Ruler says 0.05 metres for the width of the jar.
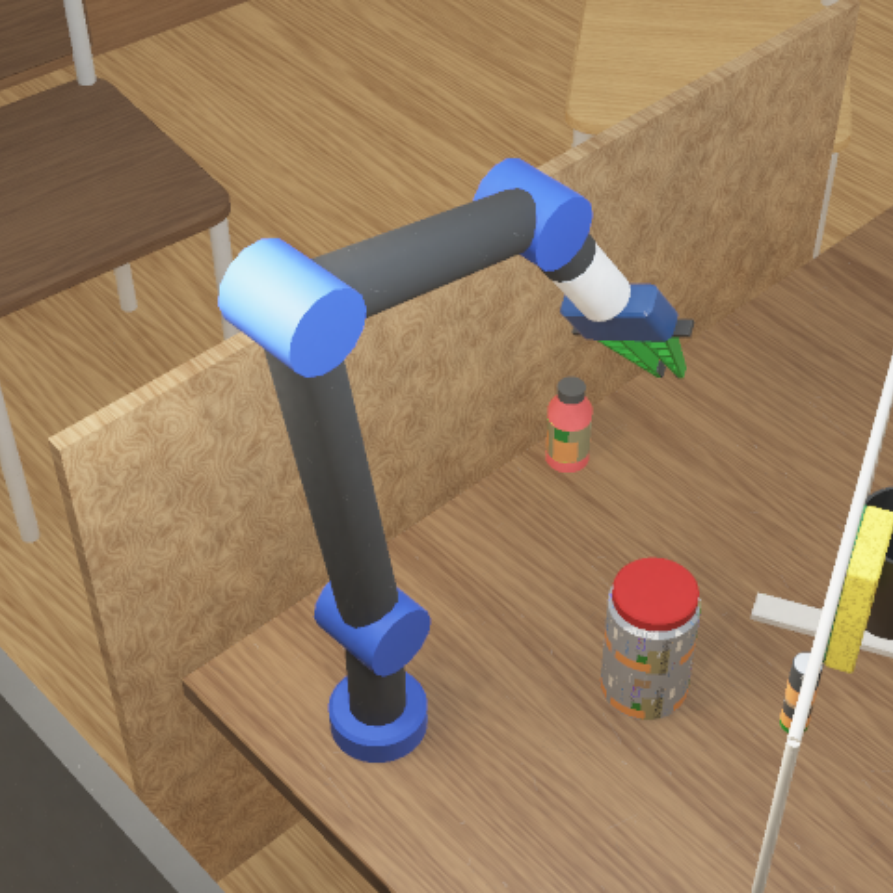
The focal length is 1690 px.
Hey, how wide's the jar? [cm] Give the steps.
Real size = 5.0 cm (your figure)
There's nothing to calculate: the width is 5.0 cm.
